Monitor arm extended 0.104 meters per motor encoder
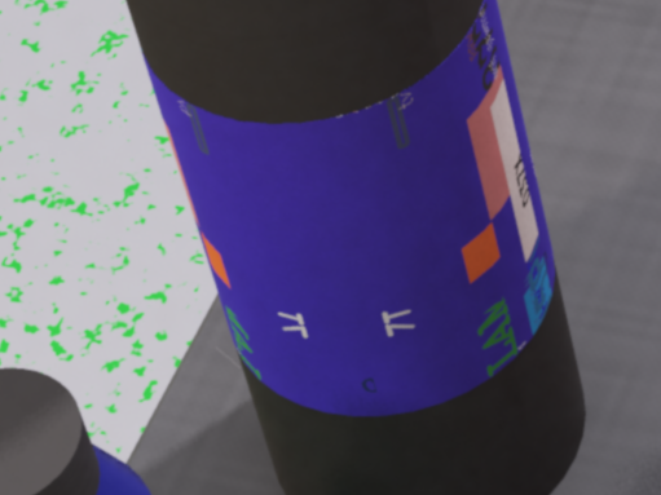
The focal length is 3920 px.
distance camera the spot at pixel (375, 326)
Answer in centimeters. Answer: 67.2 cm
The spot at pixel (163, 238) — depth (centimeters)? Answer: 166 cm
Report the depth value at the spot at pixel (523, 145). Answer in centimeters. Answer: 67.7 cm
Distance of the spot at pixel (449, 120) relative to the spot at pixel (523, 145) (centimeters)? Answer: 3.3 cm
